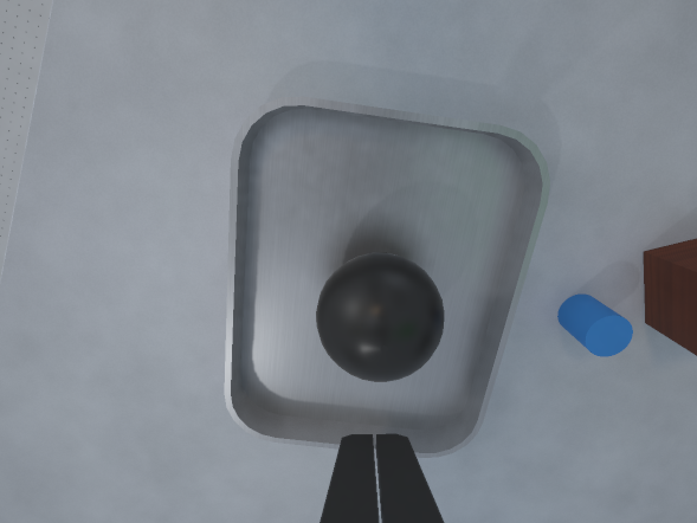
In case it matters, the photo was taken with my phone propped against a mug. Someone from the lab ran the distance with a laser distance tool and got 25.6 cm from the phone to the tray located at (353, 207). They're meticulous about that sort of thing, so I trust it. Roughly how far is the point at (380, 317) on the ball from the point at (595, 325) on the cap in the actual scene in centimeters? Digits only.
15.3
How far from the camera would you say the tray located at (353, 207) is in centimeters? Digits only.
25.6
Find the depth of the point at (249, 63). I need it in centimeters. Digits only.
23.4
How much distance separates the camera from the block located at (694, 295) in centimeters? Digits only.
22.8
